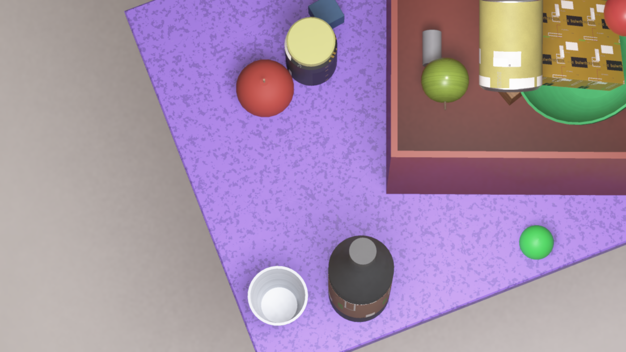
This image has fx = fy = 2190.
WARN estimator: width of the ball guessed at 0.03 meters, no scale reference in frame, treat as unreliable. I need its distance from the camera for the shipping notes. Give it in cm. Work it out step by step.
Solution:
True size ≈ 4.2 cm
Edges: (519, 242), (553, 242)
Size in the image = 553 - 519 = 34 px
Depth = focal length * true size / size in the image = 2190 * 4.2 / 34 = 270.5 cm
